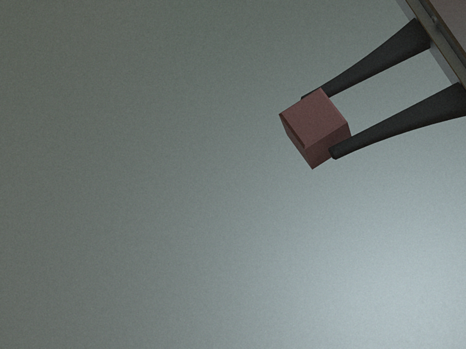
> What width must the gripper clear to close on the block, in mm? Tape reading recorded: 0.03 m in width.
30
